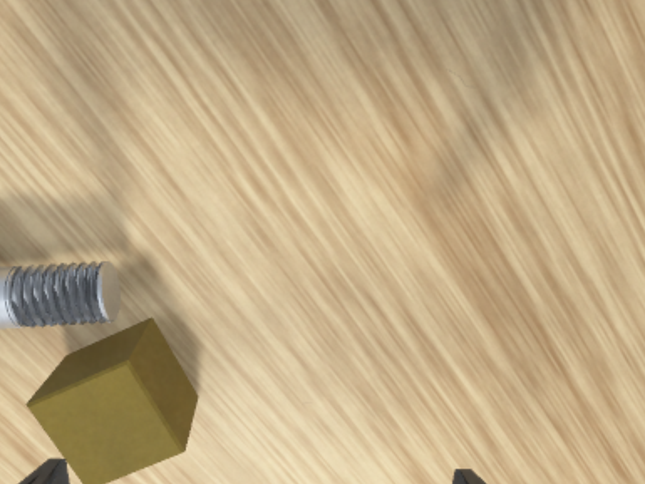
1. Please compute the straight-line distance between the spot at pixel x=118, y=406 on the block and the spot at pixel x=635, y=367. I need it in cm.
~19.4 cm
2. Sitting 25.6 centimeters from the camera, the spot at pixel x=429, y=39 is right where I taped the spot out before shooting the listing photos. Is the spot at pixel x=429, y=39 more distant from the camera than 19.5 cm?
Yes
